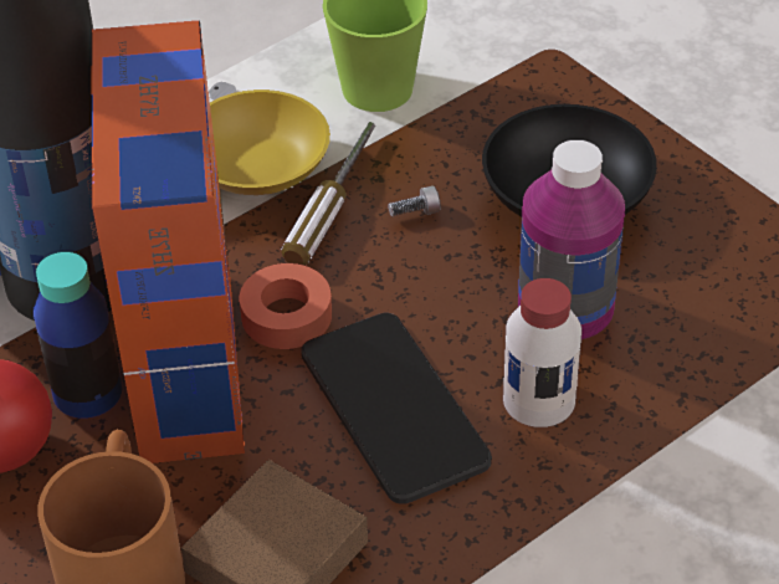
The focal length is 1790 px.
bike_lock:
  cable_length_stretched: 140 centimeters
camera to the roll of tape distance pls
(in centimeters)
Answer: Estimated at 119.8 centimeters.
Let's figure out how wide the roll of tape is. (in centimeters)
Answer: 6 centimeters, roughly.
